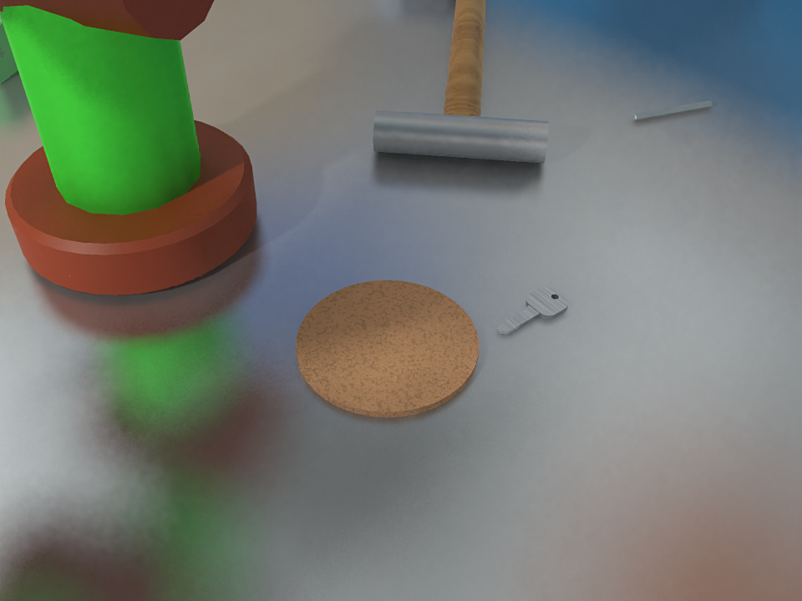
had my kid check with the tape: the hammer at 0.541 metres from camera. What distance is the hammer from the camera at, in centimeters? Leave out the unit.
54.1
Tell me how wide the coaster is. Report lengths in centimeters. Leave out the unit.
9.2
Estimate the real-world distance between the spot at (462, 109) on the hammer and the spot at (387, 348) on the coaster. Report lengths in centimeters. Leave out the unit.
20.7
